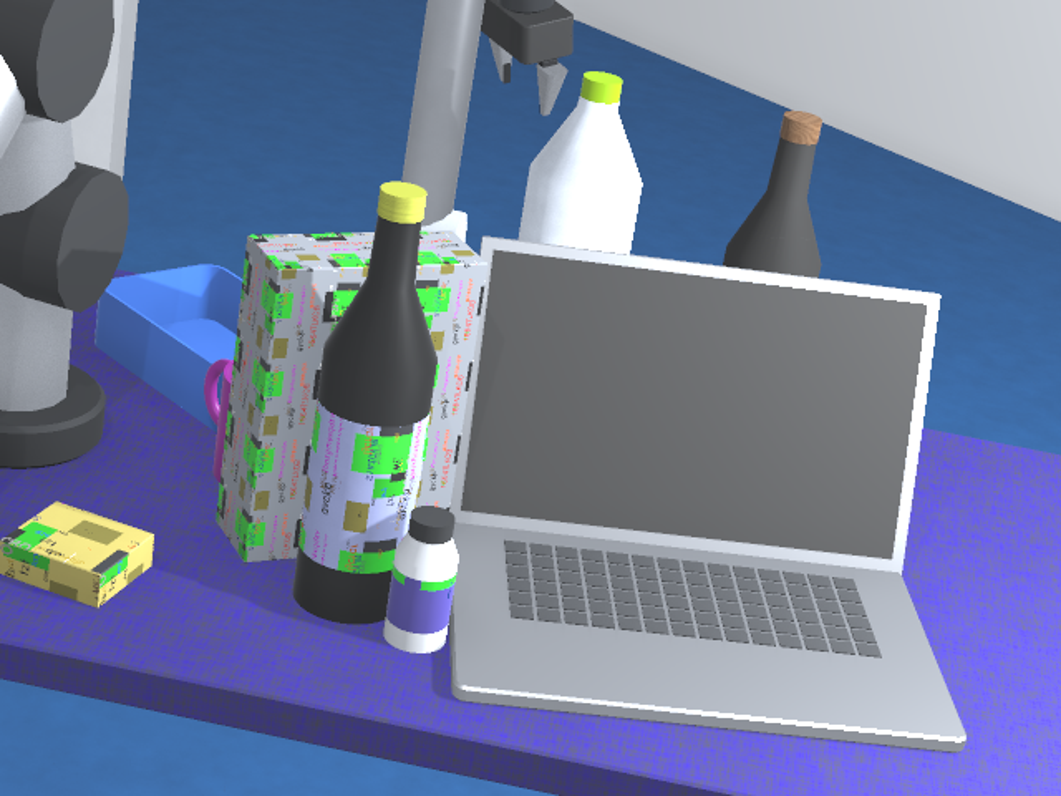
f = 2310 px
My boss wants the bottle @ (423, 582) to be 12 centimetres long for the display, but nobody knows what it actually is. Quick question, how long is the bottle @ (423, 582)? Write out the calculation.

Distance from the camera ≈ 153.9 cm
Opposite edges: (411, 650), (434, 506)
Size in the image = √((434 − 411)² + (650 − 506)²) = 146 px
Physical size = distance from the camera × size in the image ÷ focal length = 153.9 × 146 ÷ 2310 = 9.7 cm
